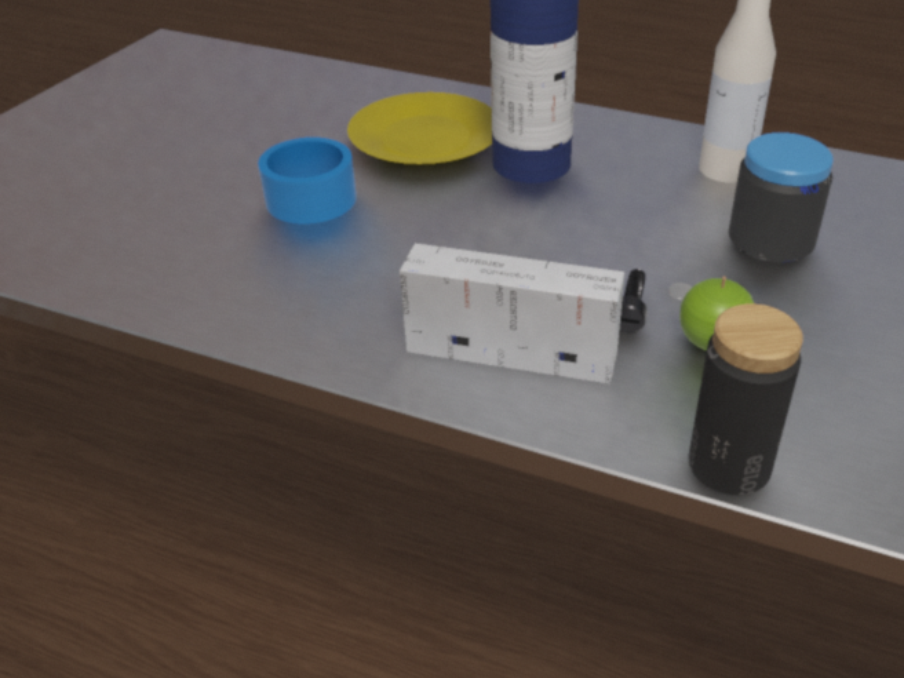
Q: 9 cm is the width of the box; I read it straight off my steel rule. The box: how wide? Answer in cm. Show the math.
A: Actual size = 9.0 cm (from the question)
So the width is 9.0 cm.
